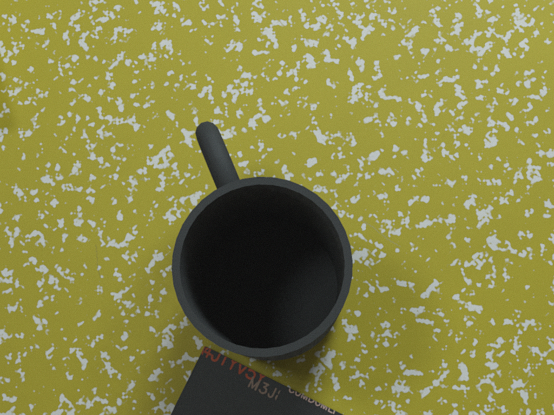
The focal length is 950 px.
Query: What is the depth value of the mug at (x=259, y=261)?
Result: 44.2 cm
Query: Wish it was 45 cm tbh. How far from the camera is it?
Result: 44.2 cm
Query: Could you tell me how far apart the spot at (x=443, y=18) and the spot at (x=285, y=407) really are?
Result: 20.2 cm
